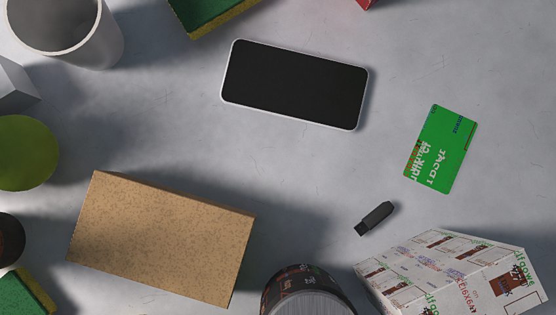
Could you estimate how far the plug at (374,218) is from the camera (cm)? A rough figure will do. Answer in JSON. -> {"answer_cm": 49}
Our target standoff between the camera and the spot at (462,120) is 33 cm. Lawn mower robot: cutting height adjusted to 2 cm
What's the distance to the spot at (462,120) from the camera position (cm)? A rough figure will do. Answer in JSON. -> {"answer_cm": 51}
